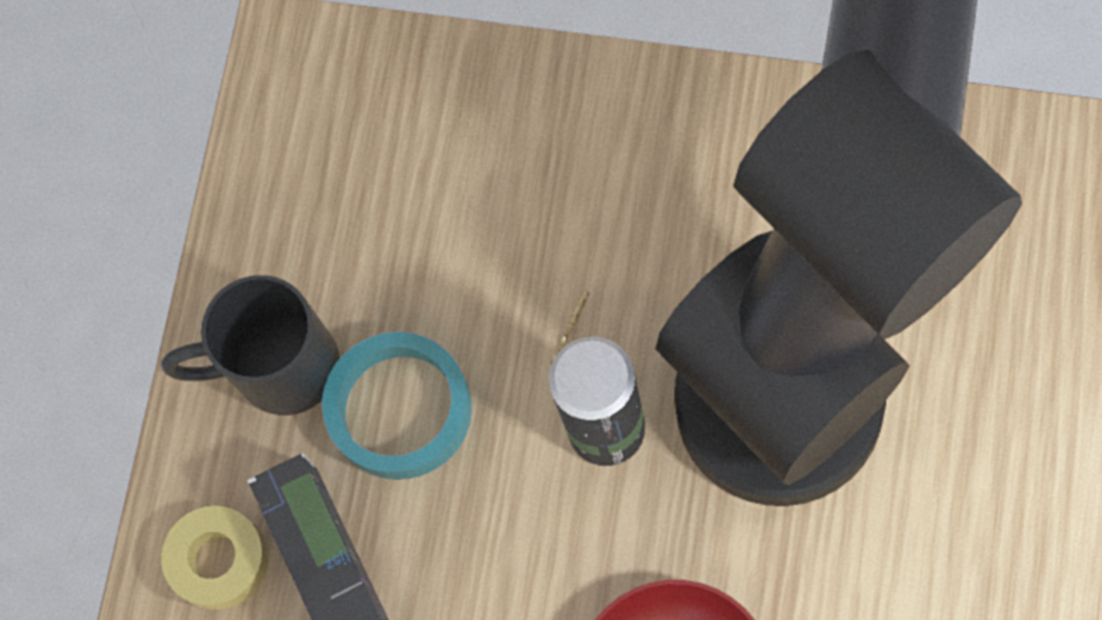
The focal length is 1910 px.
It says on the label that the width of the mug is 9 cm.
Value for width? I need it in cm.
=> 9
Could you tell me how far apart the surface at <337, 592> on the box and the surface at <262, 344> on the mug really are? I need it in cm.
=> 20
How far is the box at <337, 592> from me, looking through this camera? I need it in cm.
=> 123
